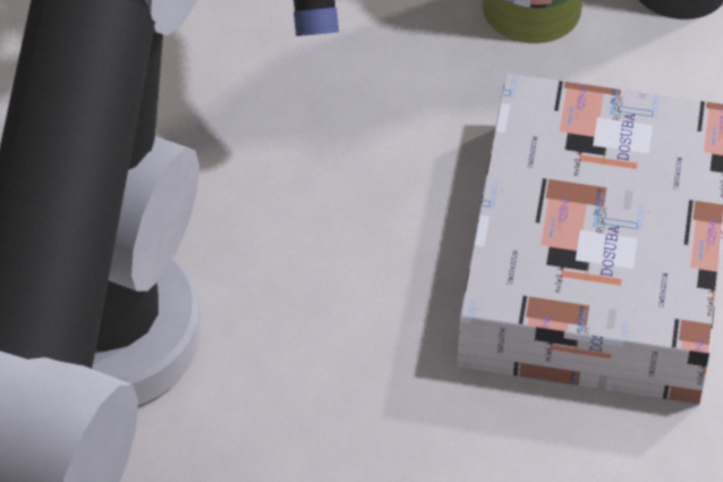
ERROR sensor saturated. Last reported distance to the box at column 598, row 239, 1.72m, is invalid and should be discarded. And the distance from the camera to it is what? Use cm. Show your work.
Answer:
Real size ~ 16.4 cm
Opposite edges: (479, 218), (719, 255)
Apparent size = sqrt((719 - 479)**2 + (255 - 218)**2) = 243 px
Focal length ~ 2590 px
Depth = focal length * real size / apparent size = 2590 * 16.4 / 243 = 174.8 cm
